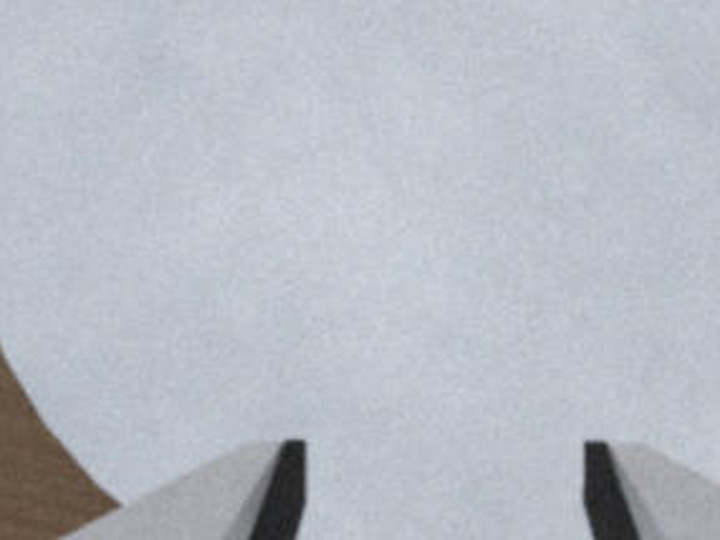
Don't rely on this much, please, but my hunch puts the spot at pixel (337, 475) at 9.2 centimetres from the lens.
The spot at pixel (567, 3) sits 33.8 centimetres from the camera.
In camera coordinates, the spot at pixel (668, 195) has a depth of 34.9 centimetres.
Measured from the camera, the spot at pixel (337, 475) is 36.6 centimetres away.
